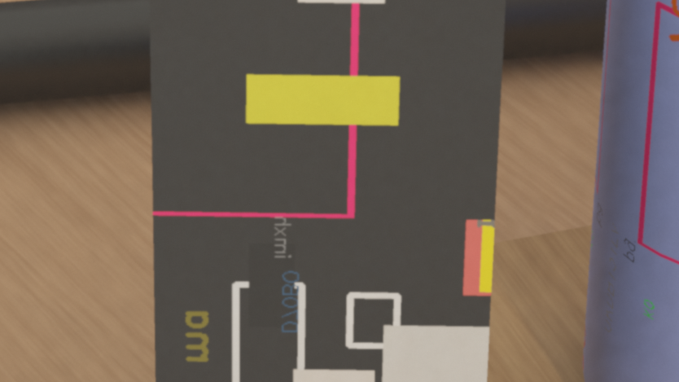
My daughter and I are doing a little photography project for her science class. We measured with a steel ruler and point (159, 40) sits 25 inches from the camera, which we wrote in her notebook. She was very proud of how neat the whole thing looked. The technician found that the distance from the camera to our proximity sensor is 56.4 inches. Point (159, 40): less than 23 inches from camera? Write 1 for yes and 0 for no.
0
